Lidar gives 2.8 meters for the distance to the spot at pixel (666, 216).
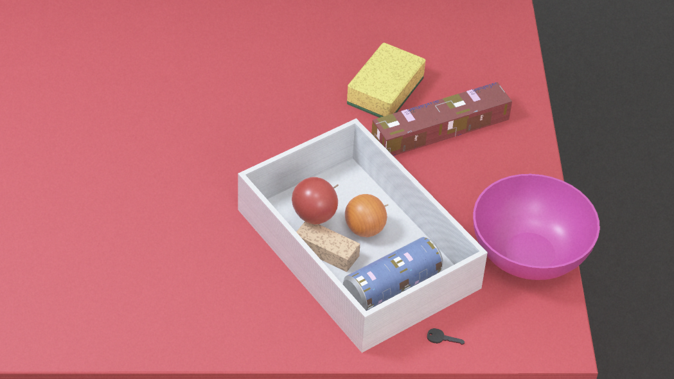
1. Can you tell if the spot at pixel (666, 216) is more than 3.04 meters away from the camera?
nope
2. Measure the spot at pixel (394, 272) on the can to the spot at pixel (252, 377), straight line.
0.2 meters
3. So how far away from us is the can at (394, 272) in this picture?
1.9 meters
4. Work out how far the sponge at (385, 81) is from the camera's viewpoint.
2.13 meters
